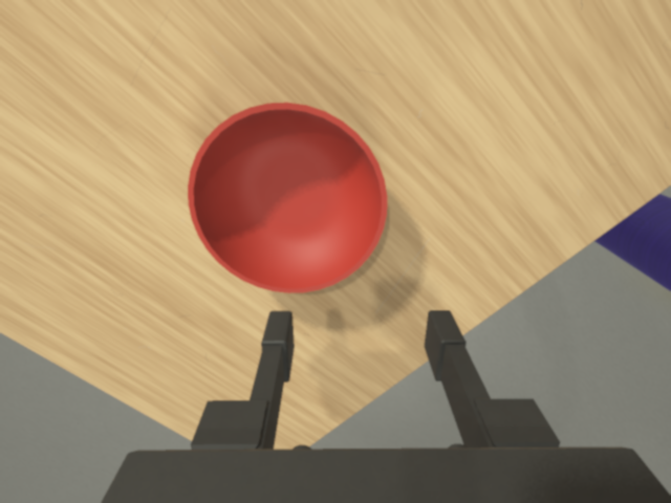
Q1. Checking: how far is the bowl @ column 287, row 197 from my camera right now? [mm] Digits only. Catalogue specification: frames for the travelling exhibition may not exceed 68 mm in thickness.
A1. 222

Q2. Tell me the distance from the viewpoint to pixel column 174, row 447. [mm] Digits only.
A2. 1542

